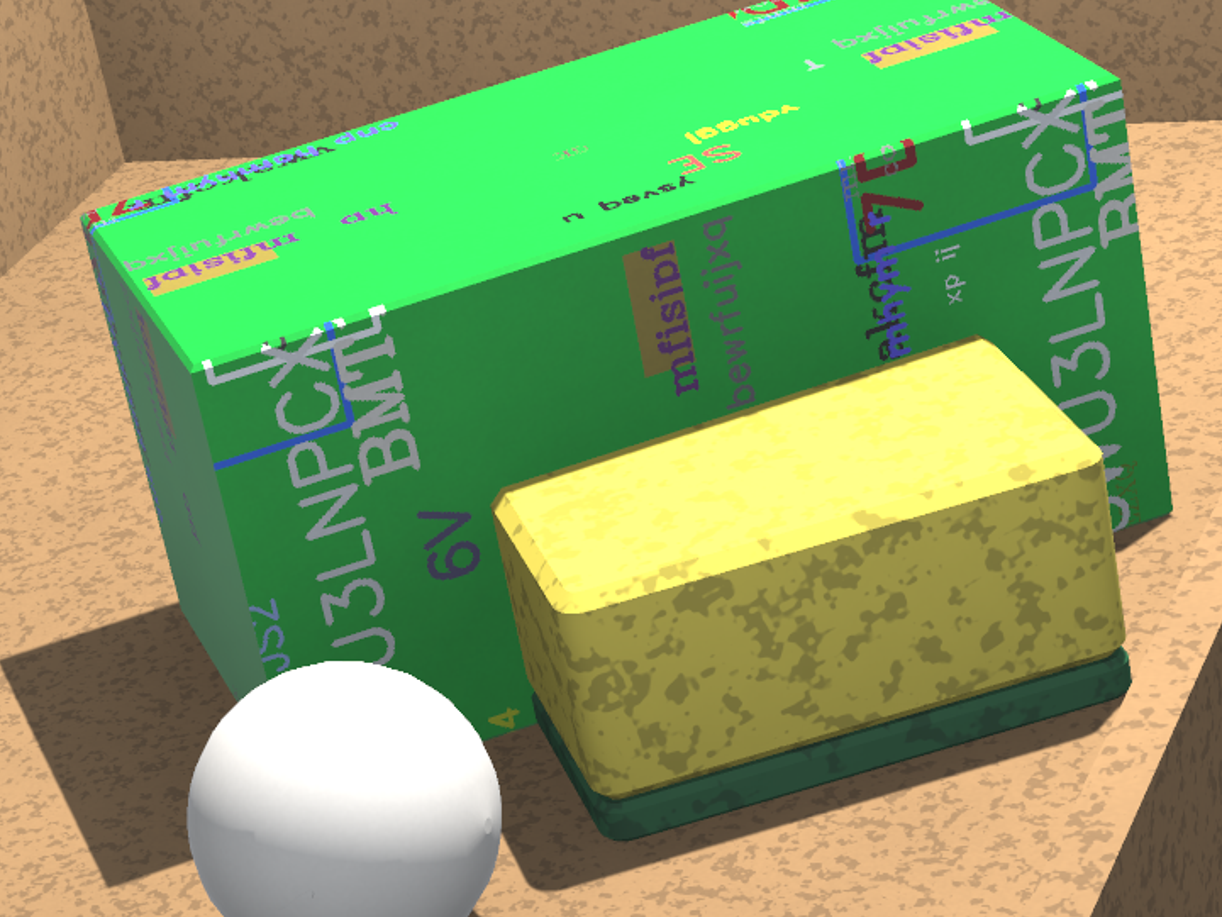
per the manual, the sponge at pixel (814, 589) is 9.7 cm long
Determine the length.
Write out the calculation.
True size ~ 9.7 cm (given)
No estimate is needed, so the answer is 9.7 cm.
